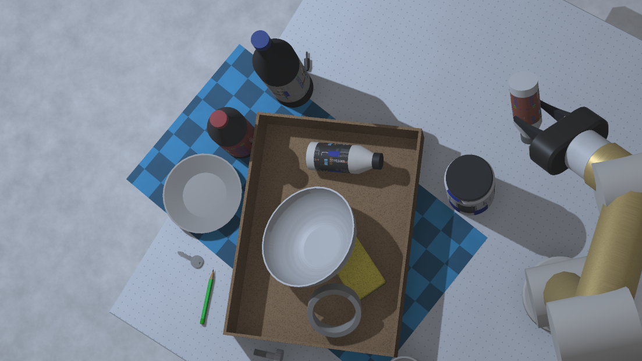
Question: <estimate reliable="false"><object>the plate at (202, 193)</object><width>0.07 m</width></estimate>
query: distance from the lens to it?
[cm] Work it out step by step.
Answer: Actual size ≈ 14.8 cm
Opposite edges: (173, 221), (230, 164)
Apparent size = √((230 - 173)² + (221 - 164)²) = 81 px
Focal length ≈ 1060 px
Distance = focal length × actual size / apparent size = 1060 × 14.8 / 81 = 193.7 cm
